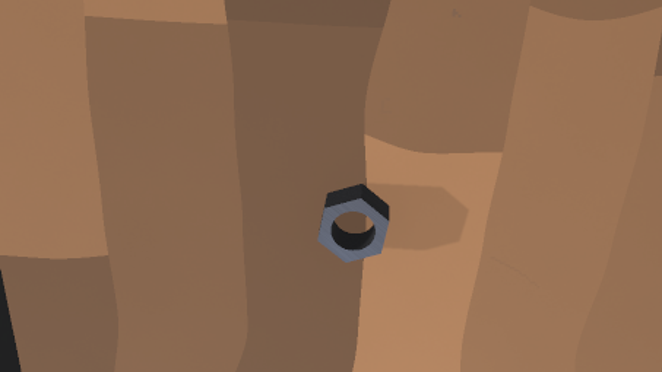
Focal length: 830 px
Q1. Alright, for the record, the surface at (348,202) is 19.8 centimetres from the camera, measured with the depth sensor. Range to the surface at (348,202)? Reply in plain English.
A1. The surface at (348,202) is at a depth of 19.8 centimetres.

